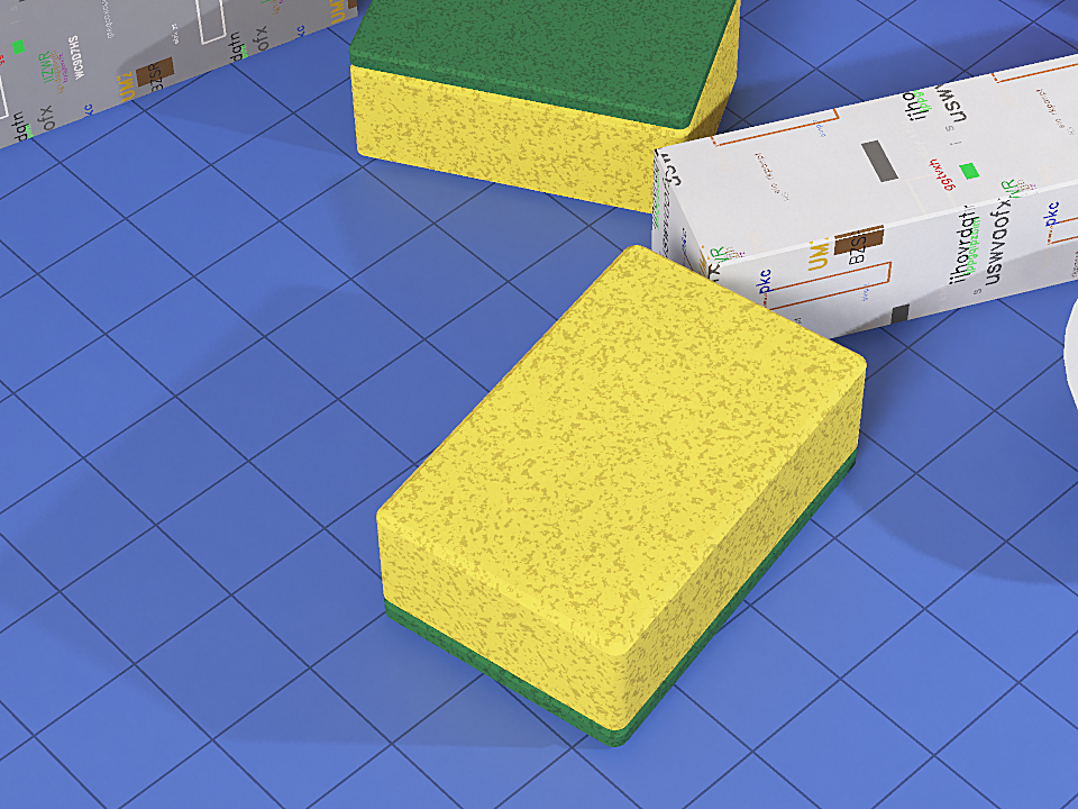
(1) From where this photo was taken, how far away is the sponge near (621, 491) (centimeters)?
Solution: approximately 66.2 cm
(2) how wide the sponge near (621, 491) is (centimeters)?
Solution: approximately 7.8 cm
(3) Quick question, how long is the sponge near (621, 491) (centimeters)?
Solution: approximately 11.2 cm
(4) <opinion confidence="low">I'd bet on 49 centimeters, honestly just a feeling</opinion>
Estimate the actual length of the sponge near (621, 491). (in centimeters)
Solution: approximately 11.2 cm
